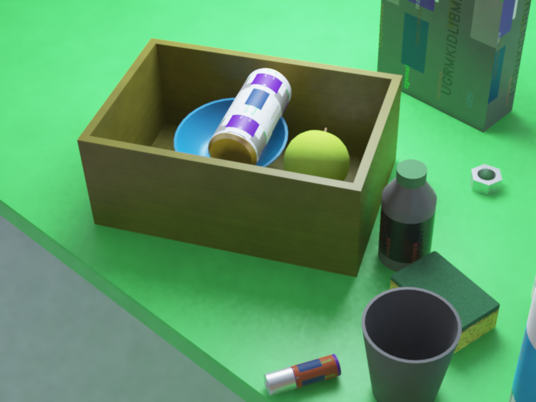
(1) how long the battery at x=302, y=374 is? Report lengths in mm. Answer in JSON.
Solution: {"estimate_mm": 72}
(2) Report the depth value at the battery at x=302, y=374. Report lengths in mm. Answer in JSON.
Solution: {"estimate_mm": 880}
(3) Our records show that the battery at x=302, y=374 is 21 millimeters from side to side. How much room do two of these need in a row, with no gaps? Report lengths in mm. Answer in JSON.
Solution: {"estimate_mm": 42}
